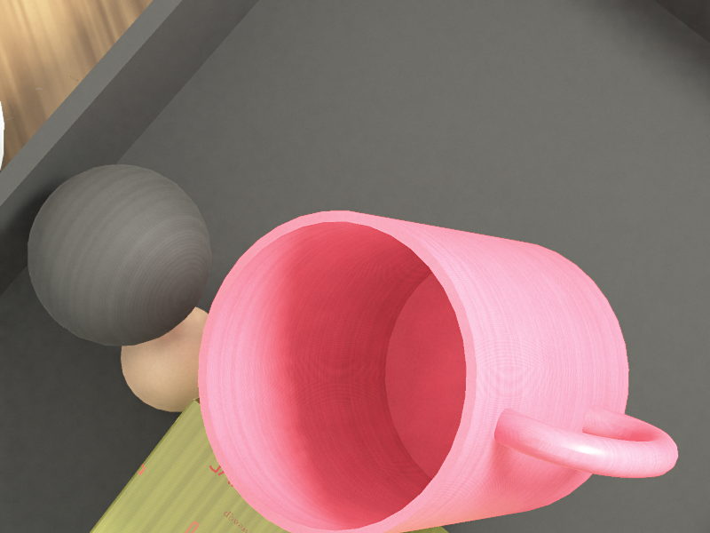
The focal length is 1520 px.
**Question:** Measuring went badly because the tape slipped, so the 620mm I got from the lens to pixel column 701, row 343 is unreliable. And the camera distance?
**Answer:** 580mm

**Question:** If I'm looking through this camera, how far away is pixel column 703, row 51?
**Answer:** 601mm

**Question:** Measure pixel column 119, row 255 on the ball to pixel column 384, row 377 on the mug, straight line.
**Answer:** 102mm

